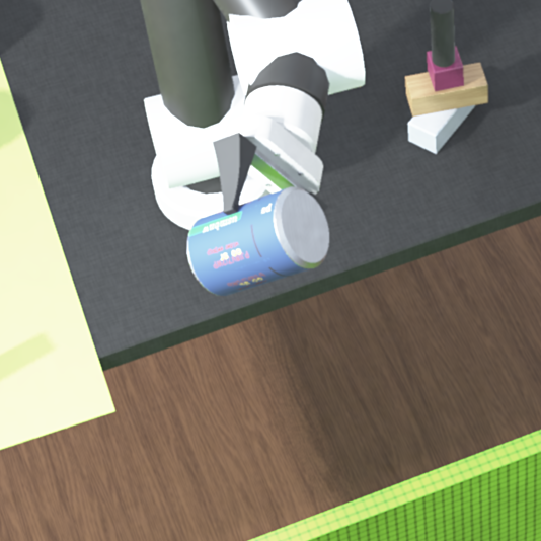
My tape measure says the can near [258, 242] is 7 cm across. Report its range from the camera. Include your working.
Real size = 7.0 cm (as stated)
Edges: (245, 203), (271, 281)
Apparent size = √((271 − 245)² + (281 − 203)²) = 82 px
Focal length ≈ 2040 px
Depth = focal length × real size ÷ apparent size = 2040 × 7.0 ÷ 82 = 174.1 cm
